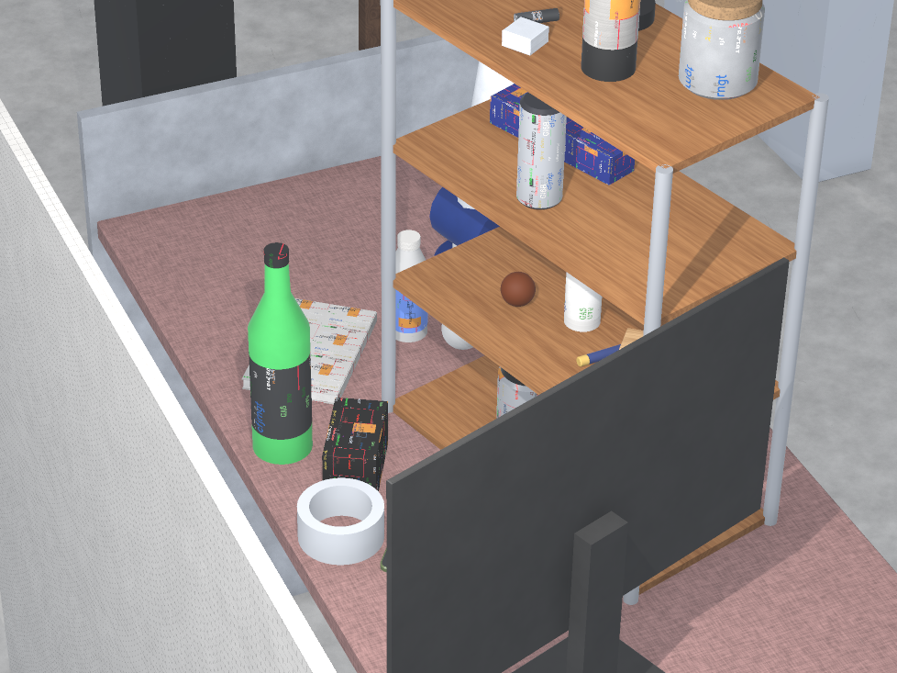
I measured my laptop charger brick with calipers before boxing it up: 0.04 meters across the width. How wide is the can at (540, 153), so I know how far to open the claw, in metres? ~0.05 meters
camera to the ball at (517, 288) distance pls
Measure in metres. ~3.1 meters
